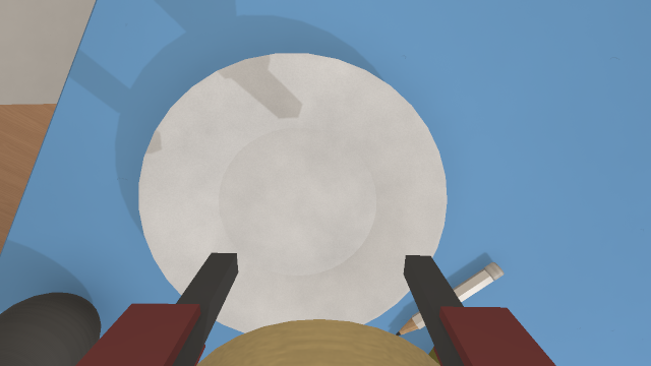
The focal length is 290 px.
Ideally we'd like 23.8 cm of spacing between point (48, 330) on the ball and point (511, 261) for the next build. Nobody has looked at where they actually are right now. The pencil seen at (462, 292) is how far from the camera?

Around 21.2 cm.

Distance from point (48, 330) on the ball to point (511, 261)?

Around 30.5 cm.

